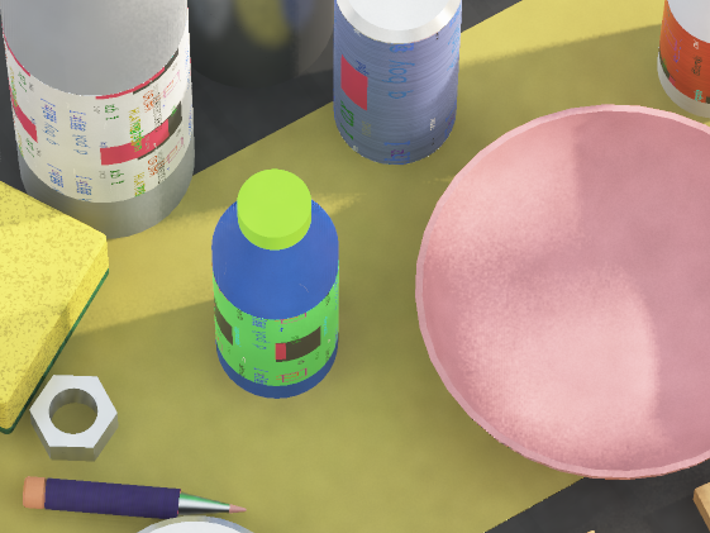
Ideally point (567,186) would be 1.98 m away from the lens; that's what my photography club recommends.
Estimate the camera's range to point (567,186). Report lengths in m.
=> 2.51
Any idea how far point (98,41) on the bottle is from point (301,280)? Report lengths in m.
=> 0.13
